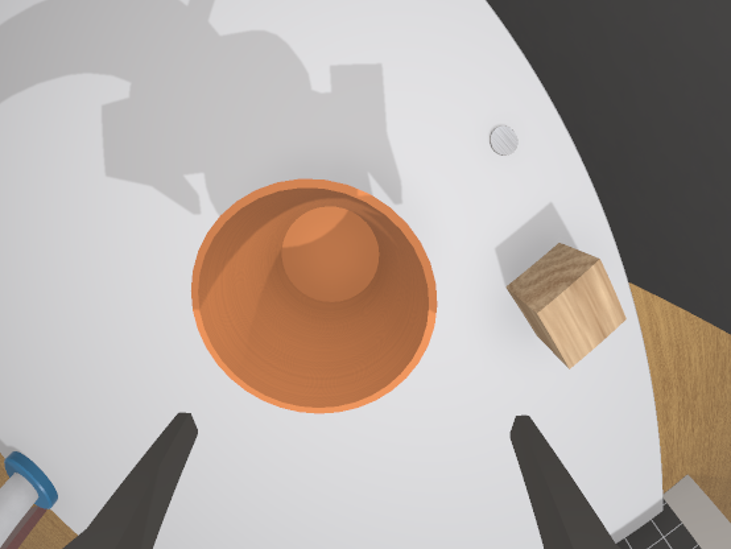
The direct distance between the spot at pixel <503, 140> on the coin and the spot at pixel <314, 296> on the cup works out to 0.15 meters.
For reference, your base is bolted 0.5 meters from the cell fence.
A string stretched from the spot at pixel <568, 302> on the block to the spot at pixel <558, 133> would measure 0.11 meters.
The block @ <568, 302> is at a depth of 0.18 meters.
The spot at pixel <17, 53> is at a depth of 0.17 meters.
